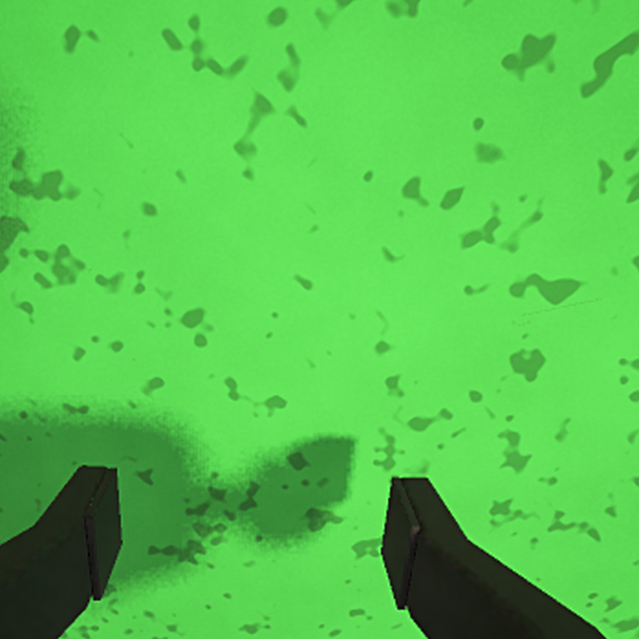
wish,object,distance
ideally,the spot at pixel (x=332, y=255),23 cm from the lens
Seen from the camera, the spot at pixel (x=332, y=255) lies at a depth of 13 cm.
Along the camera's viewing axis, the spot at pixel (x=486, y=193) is 13 cm out.
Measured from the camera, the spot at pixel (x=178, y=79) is 11 cm away.
